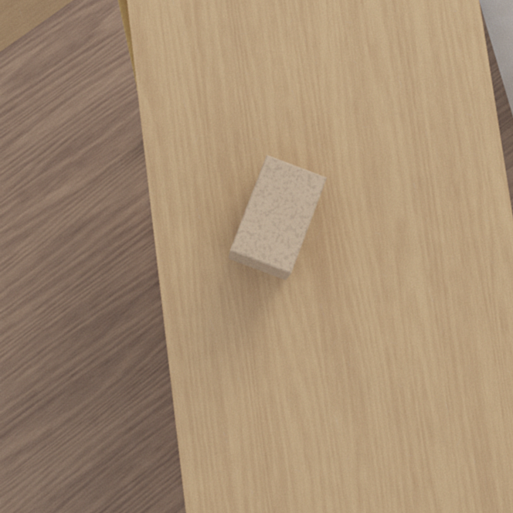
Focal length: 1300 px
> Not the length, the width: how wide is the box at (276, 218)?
38mm
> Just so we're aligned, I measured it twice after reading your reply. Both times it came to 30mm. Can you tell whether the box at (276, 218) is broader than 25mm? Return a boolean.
True
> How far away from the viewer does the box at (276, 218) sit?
615mm
